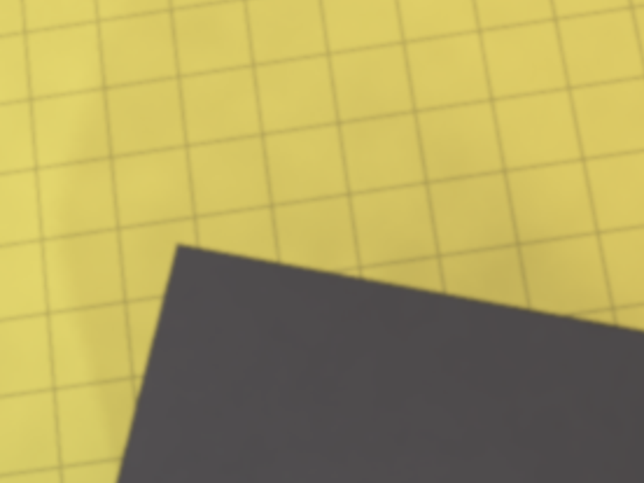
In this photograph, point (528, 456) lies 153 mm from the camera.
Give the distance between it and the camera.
153 mm
